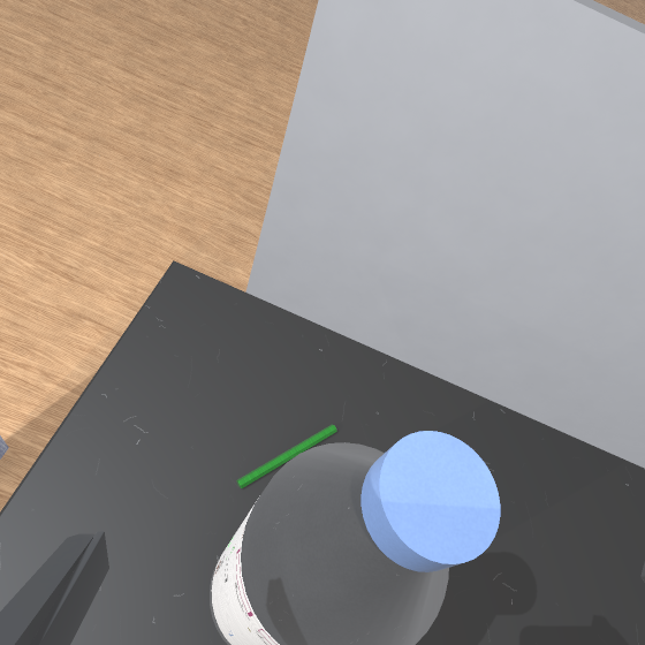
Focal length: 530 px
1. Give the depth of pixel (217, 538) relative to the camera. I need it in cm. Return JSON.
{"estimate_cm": 30.5}
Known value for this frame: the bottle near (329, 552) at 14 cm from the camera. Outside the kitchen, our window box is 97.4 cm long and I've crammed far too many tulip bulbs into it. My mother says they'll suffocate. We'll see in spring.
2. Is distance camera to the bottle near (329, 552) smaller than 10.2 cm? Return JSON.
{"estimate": false}
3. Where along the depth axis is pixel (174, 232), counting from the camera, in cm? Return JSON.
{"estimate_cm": 152.2}
